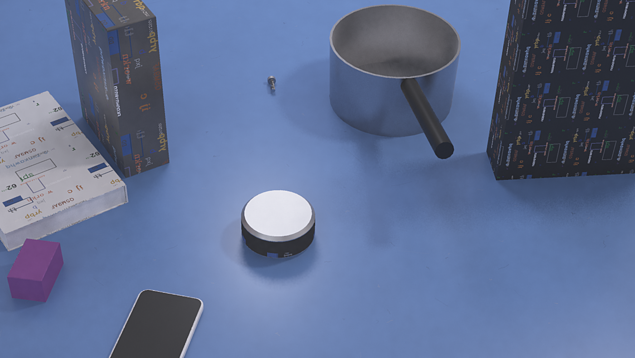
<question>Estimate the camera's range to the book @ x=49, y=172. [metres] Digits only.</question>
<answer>1.29</answer>
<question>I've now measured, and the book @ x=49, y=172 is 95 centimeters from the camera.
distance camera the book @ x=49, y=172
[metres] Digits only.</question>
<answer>0.95</answer>
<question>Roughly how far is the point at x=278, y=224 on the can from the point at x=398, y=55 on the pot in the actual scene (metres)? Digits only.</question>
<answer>0.29</answer>
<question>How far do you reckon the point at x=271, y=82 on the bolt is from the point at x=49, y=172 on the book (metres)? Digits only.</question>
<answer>0.25</answer>
